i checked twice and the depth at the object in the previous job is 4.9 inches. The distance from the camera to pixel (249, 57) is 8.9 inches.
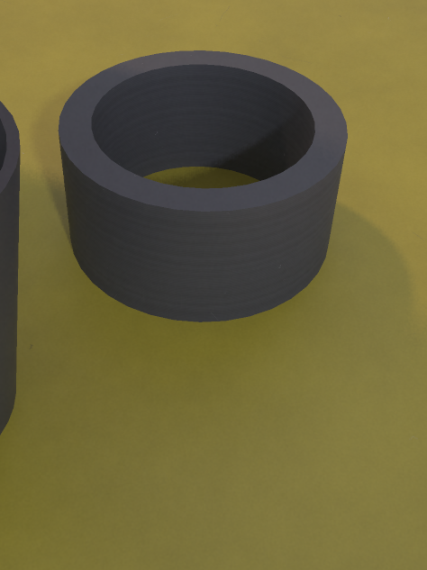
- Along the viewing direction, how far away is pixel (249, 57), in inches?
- 8.9 inches.
